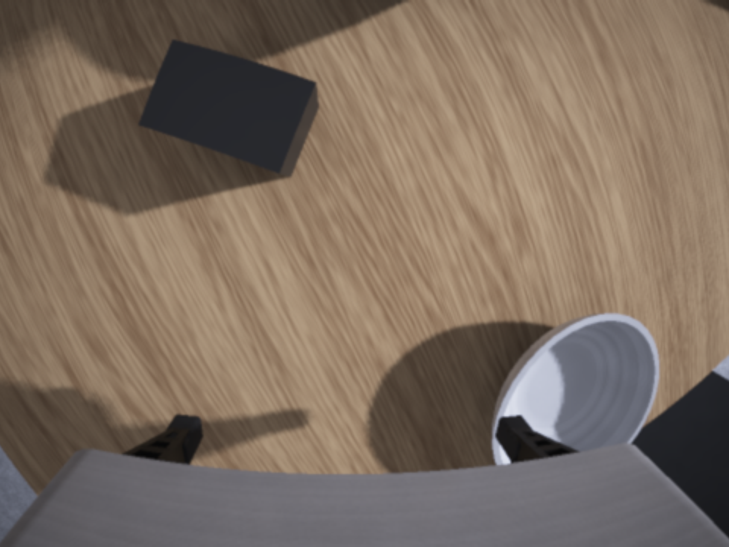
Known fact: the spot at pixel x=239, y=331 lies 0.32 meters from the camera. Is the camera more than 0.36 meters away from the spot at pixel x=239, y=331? nope
